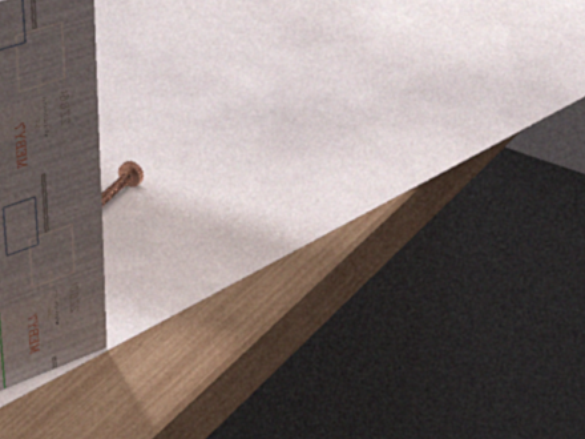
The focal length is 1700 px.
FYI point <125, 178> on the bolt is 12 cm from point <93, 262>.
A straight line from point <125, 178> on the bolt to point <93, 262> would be 12 cm long.
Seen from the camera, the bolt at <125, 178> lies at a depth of 75.5 cm.
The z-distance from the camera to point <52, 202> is 61.4 cm.
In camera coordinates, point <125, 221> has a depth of 74.1 cm.
